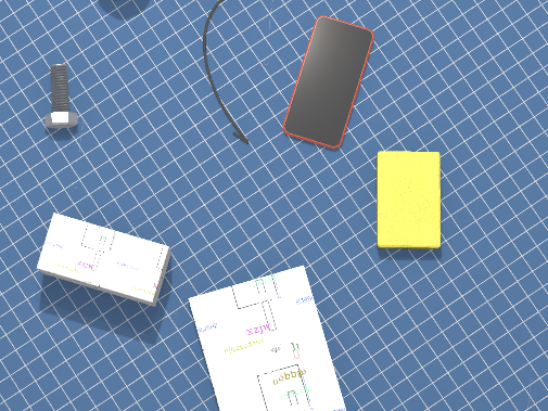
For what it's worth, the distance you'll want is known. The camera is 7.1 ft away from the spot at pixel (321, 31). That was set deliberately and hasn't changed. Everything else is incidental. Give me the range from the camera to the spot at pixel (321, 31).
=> 7.1 ft
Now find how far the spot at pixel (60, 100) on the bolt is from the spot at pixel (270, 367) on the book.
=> 1.2 ft
